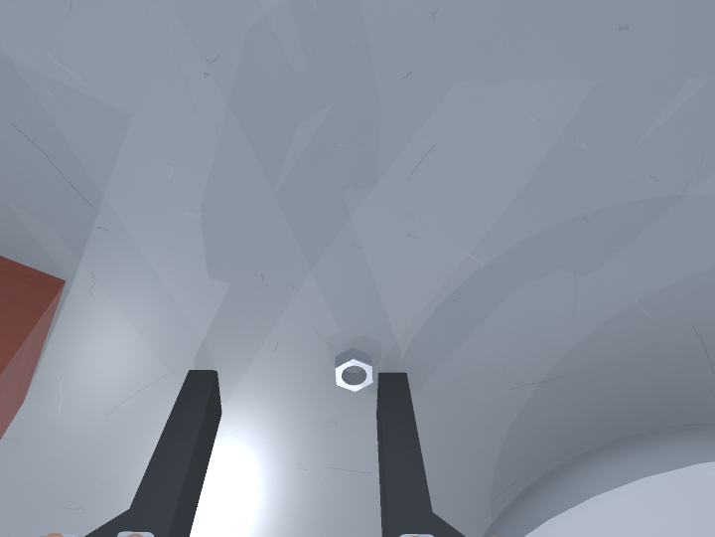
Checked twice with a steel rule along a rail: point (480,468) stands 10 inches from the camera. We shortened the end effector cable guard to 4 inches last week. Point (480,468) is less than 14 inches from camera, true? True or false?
True
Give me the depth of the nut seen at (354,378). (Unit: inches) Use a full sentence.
The nut seen at (354,378) has a depth from the camera of 9 inches.
